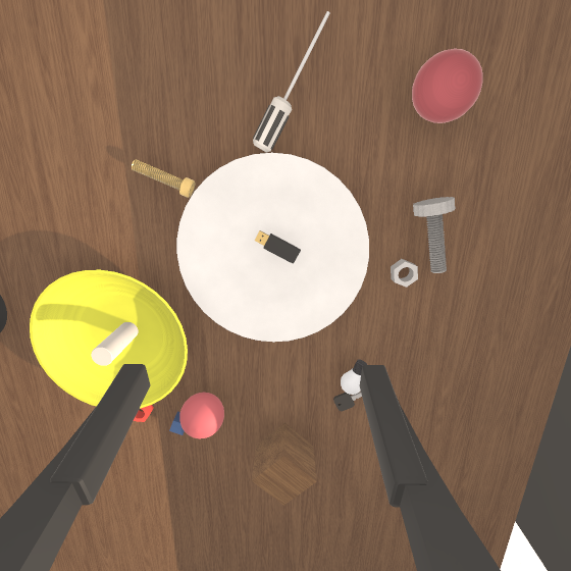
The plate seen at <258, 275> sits 38 cm from the camera.
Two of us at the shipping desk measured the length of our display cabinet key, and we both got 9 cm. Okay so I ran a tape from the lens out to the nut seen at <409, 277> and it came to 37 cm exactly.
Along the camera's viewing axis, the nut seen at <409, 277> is 37 cm out.
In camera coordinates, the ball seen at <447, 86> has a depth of 27 cm.
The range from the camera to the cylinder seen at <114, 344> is 35 cm.
